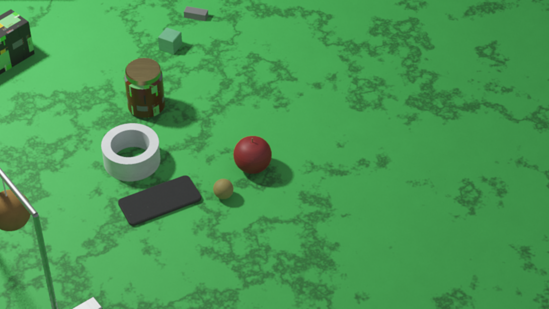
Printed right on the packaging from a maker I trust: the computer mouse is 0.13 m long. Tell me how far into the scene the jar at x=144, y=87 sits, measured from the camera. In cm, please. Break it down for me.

Actual size ≈ 12.1 cm
Opposite edges: (141, 57), (148, 117)
Apparent size = √((148 − 141)² + (117 − 57)²) = 60 px
Focal length ≈ 1200 px
Depth = focal length × actual size ÷ apparent size = 1200 × 12.1 ÷ 60 = 242.0 cm
